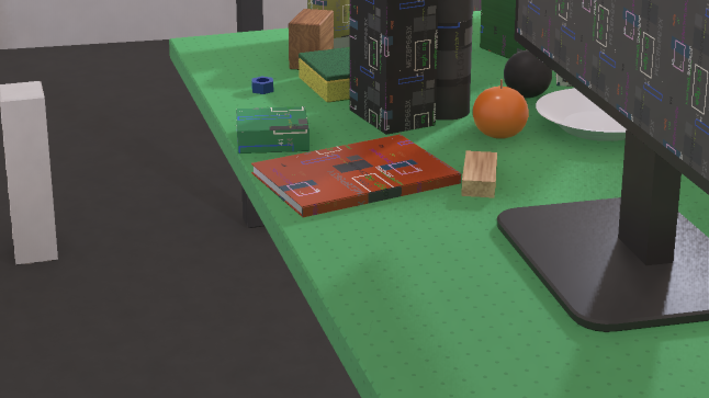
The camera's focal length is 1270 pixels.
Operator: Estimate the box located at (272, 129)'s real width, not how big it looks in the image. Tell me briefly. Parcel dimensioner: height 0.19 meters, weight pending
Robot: Close to 0.08 meters.
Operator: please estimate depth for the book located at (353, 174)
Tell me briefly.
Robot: The camera is 1.27 meters from the book located at (353, 174).
